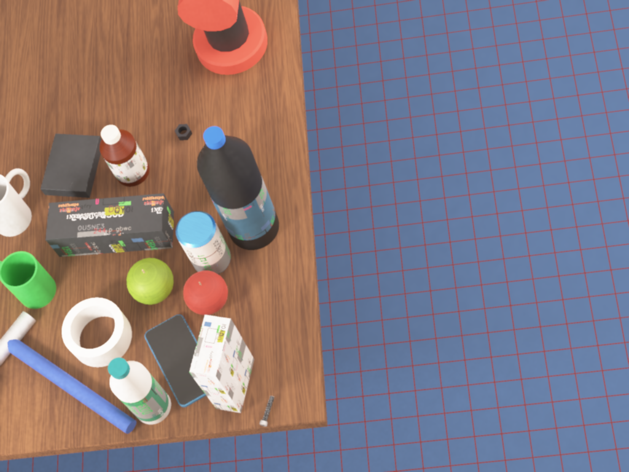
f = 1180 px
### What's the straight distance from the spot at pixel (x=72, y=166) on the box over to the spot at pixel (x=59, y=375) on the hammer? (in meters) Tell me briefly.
Approximately 0.39 m.

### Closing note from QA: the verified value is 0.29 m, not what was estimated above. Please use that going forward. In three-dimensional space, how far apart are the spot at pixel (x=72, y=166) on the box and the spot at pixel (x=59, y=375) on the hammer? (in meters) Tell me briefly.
0.29 m

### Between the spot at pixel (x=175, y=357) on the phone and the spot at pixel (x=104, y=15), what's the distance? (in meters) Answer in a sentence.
It comes to 0.54 m.

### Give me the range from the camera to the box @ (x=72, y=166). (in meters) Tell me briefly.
1.56 m.

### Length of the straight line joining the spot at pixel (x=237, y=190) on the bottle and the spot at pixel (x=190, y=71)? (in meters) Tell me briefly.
0.33 m

